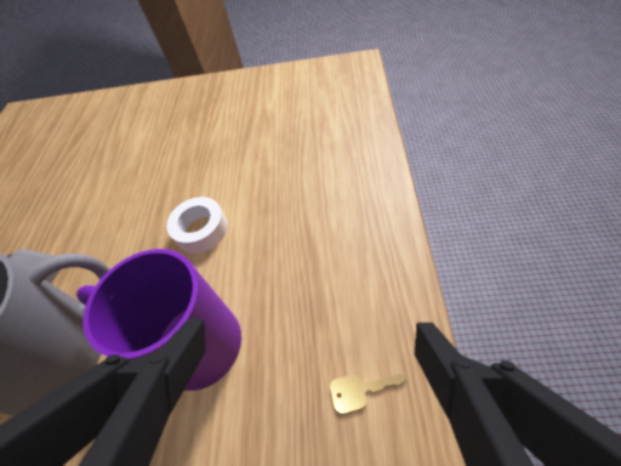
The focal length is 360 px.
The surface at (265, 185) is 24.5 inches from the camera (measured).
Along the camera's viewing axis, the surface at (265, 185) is 24.5 inches out.
